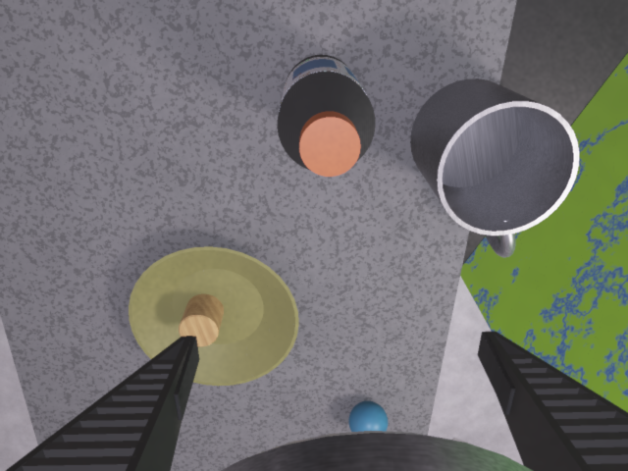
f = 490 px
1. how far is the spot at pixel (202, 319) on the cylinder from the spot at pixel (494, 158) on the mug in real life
275 millimetres
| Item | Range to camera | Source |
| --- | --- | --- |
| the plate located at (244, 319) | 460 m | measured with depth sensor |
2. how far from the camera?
It looks closer to 457 millimetres, so I'd double-check that 460 m.
